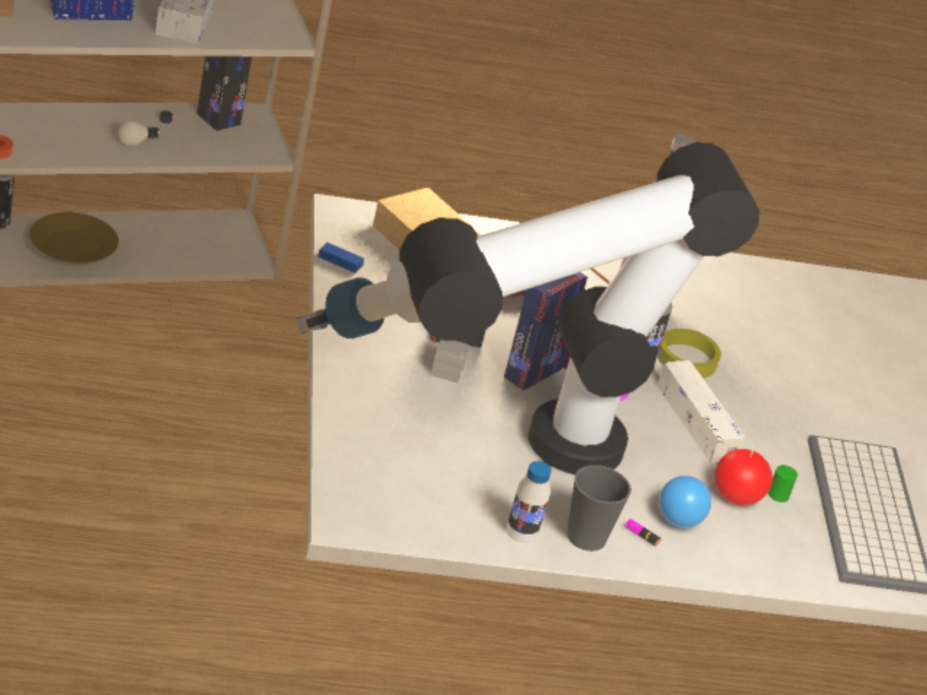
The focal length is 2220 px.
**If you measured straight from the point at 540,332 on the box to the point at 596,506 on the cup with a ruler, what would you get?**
0.34 m

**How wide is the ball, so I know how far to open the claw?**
0.07 m

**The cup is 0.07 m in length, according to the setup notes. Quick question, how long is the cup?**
0.07 m

